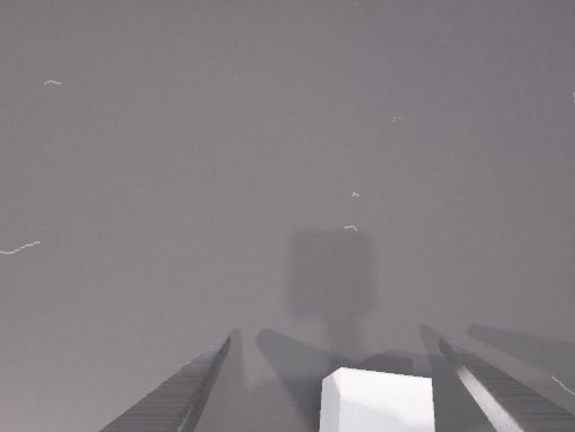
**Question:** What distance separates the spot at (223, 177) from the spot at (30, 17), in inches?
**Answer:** Approx. 5.7 inches.

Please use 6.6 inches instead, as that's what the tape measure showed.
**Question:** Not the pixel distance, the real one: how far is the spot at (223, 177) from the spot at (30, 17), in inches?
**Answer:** 6.6 inches.

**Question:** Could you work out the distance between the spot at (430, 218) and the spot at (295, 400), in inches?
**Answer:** Approx. 5.1 inches.

